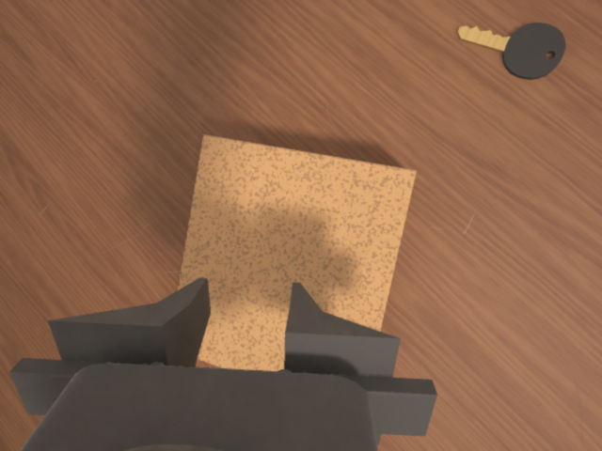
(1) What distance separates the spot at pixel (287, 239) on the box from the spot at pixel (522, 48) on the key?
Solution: Just about 6 in.
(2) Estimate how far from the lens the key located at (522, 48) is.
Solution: That's 7.3 in.
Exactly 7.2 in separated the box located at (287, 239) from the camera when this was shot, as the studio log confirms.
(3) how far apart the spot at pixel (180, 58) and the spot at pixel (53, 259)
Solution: It comes to 7.2 in.
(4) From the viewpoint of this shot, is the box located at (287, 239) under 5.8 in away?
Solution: no
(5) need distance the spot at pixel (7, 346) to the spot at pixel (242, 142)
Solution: 11.1 in
